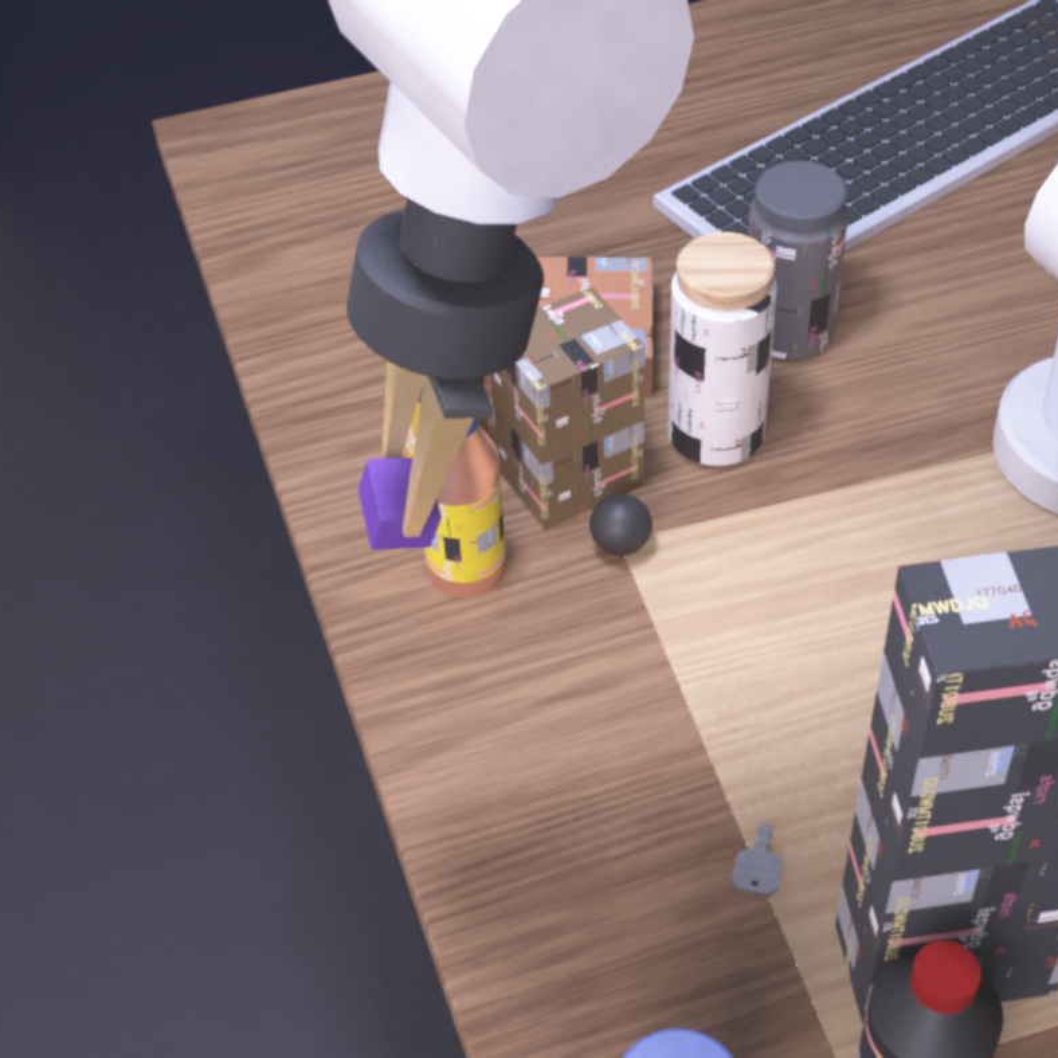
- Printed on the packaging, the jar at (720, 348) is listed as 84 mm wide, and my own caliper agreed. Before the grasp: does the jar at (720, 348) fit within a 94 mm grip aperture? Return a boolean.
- True
